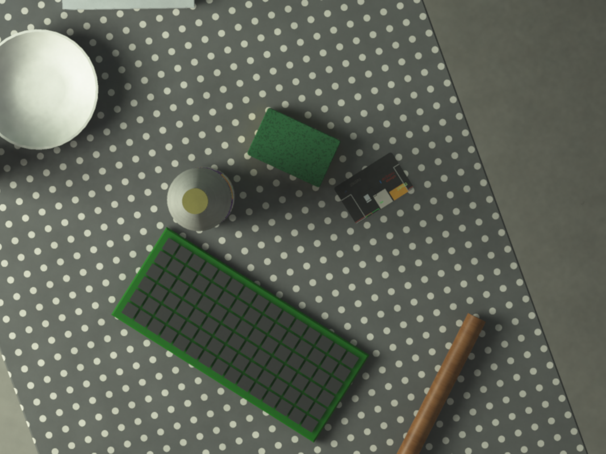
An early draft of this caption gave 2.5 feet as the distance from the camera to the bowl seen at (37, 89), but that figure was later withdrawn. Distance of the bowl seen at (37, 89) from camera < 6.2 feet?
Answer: no
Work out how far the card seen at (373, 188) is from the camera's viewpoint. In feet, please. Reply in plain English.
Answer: That's 12.7 feet.
